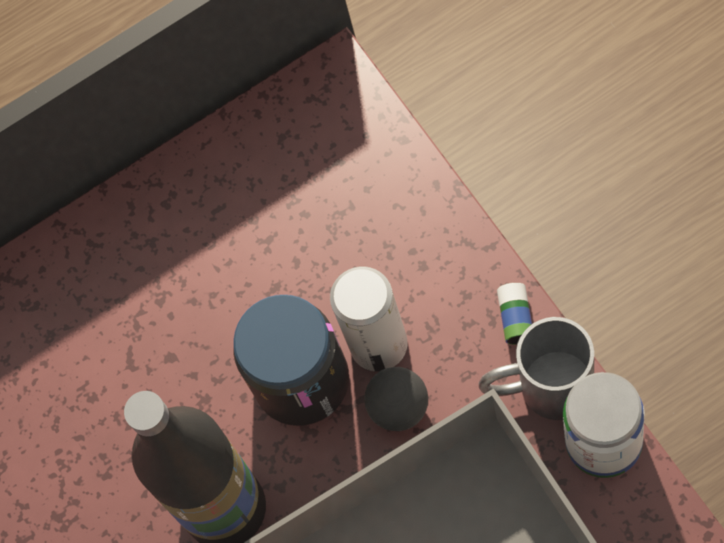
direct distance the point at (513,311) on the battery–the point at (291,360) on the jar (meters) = 0.22
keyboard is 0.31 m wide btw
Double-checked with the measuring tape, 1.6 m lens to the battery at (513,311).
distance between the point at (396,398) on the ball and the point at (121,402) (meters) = 0.26
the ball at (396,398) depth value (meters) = 1.55
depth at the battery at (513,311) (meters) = 1.6
